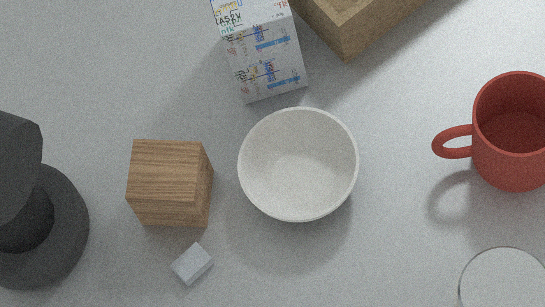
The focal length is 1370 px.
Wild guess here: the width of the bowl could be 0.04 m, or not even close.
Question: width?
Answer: I'd say 0.11 m.

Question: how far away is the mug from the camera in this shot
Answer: The camera is 1.24 m from the mug.

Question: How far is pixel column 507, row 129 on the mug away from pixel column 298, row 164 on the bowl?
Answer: Just about 0.19 m.

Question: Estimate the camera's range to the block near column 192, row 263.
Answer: That's 1.22 m.

